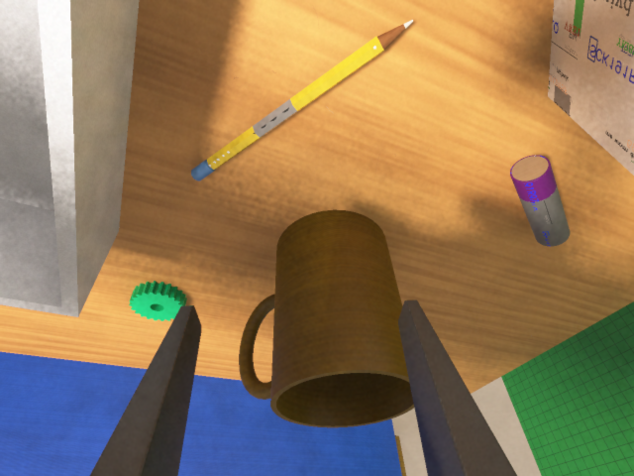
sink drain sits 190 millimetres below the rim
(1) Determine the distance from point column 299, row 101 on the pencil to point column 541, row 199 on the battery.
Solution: Approximately 154 millimetres
